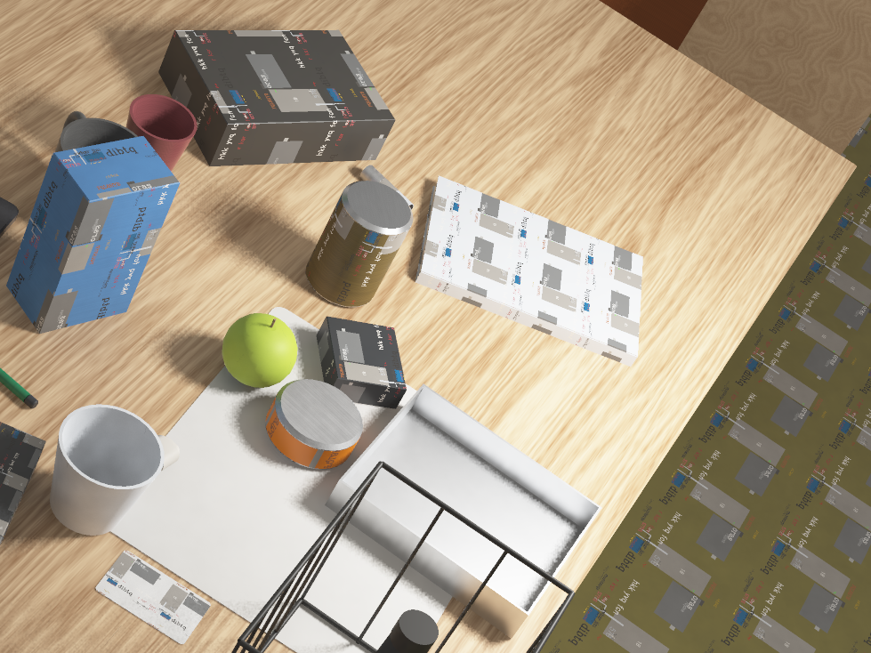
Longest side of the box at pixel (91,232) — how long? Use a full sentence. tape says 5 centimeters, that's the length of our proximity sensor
The span of the box at pixel (91,232) along its longest direction is 19 centimeters.
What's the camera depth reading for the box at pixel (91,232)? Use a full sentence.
Measured from the camera, the box at pixel (91,232) is 173 centimeters away.
